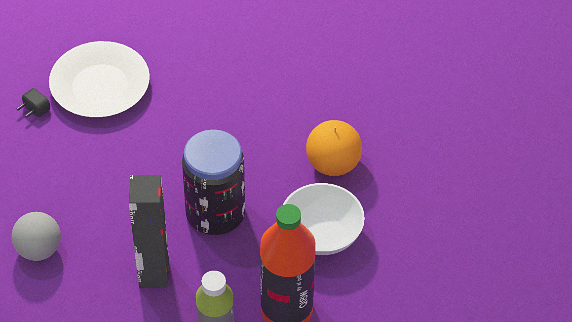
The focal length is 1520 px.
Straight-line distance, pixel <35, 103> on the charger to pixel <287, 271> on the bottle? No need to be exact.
About 0.5 m.

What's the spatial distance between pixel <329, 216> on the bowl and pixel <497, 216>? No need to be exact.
About 0.2 m.

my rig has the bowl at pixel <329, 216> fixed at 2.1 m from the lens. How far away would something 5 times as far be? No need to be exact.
10.5 m.

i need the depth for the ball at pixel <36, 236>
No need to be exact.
About 2 m.

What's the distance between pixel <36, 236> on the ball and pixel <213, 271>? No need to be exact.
About 0.3 m.

